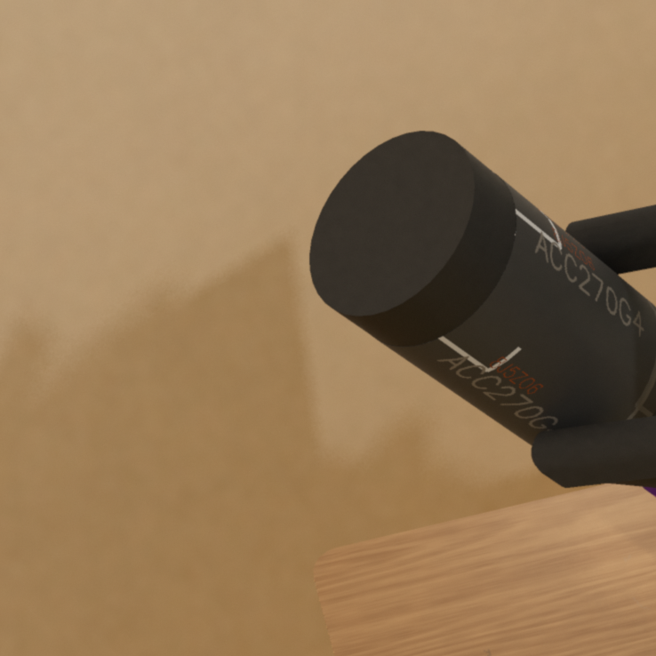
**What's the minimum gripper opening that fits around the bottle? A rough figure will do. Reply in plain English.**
For the bottle, the width is 4 centimetres.

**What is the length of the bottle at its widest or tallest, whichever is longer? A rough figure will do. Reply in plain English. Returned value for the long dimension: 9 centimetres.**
Along its longest axis, the bottle measures 9 centimetres.

